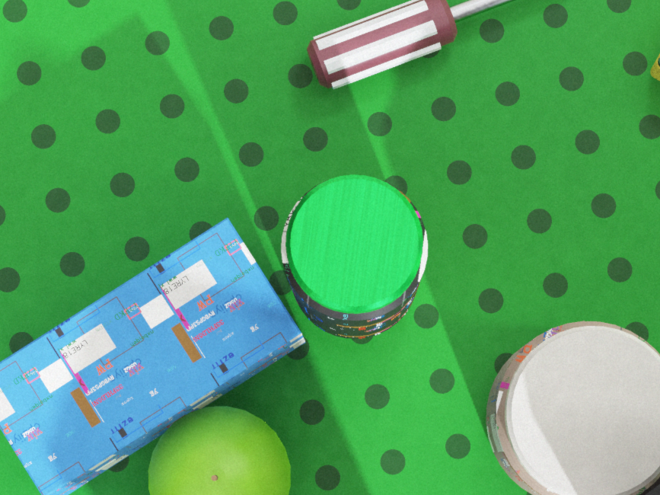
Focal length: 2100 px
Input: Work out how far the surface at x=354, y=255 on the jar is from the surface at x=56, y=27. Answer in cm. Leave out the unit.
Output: 24.5
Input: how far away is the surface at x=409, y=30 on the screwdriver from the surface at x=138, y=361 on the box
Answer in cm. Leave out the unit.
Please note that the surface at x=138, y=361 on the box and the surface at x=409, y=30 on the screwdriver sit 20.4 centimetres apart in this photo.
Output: 20.4
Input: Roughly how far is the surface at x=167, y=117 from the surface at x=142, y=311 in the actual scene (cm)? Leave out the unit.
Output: 12.3
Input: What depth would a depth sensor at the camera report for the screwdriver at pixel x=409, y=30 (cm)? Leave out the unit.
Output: 98.7
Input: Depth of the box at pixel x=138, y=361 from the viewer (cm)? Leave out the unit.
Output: 92.6
